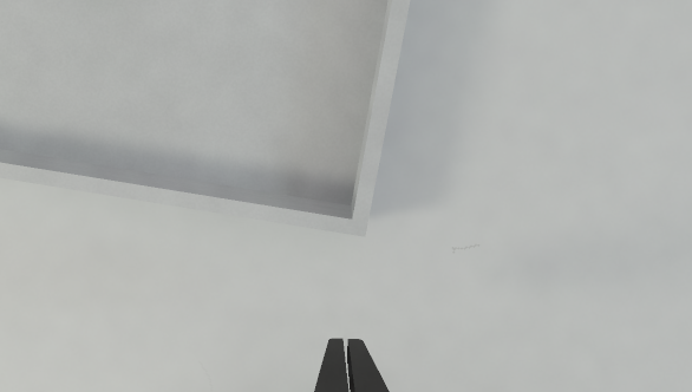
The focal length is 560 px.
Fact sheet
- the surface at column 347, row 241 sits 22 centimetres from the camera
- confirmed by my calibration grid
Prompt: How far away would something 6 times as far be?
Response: That comes to 132 centimetres.

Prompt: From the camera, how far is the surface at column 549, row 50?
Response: Seen from the camera, the surface at column 549, row 50 lies at a depth of 20.4 centimetres.

